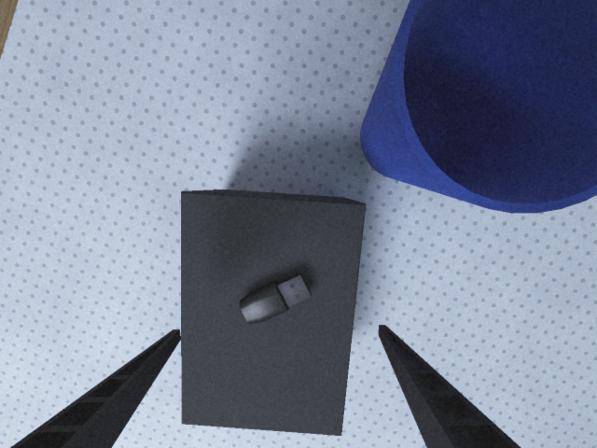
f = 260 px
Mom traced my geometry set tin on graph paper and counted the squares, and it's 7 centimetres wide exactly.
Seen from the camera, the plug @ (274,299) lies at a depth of 11.4 centimetres.
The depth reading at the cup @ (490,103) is 13.5 centimetres.
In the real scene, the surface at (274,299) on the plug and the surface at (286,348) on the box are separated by 3.2 centimetres, point to point.
